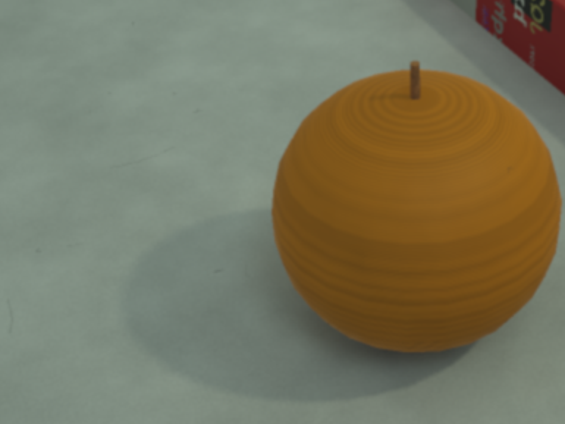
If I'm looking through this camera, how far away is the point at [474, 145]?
27 cm
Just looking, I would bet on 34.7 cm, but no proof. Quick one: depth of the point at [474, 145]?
27 cm
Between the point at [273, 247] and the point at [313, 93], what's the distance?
9.1 cm
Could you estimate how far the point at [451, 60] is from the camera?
43.5 cm
